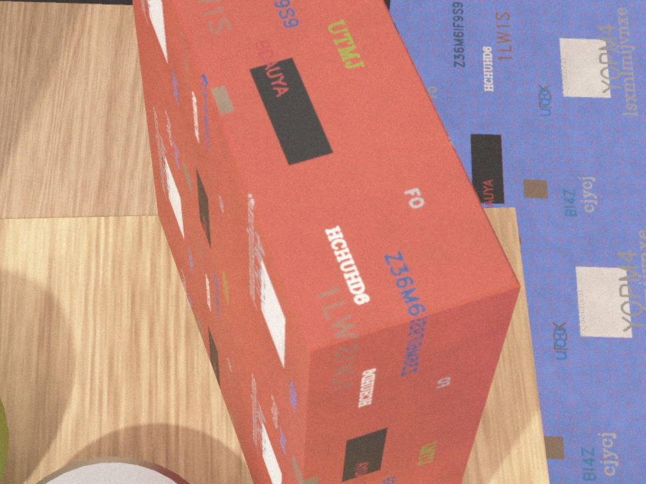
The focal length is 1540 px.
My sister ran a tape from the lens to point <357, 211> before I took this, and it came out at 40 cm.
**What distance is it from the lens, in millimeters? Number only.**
400

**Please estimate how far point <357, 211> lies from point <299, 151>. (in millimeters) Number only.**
24

